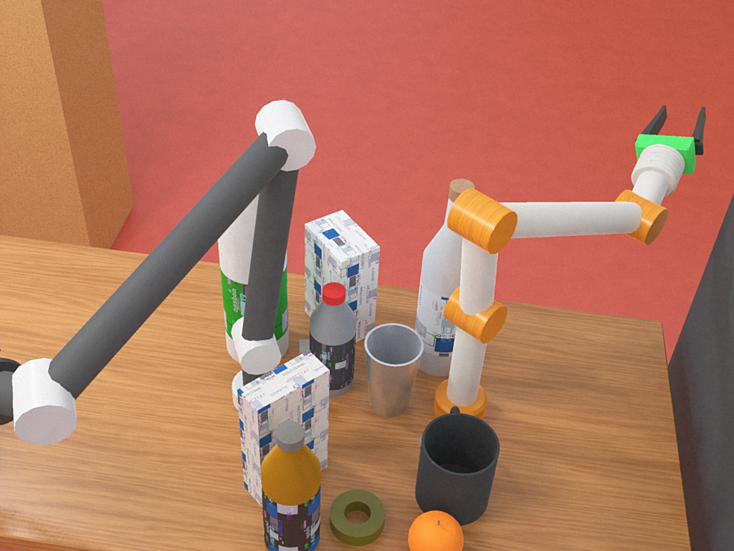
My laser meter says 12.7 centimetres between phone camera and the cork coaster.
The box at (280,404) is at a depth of 103 centimetres.
